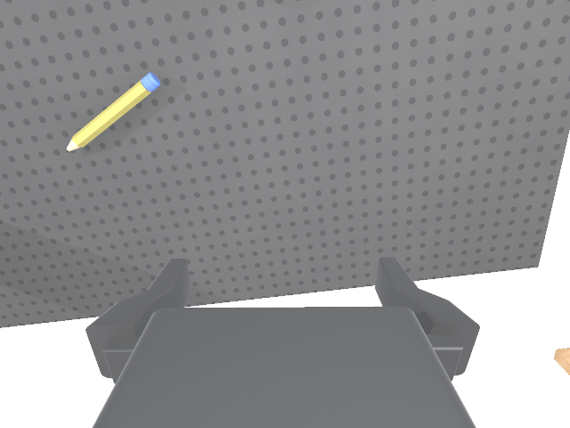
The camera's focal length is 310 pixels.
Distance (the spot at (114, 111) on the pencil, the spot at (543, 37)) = 12 inches.
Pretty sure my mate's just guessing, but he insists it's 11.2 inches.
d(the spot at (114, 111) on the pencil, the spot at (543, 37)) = 12 inches.
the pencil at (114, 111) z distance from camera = 8.8 inches.
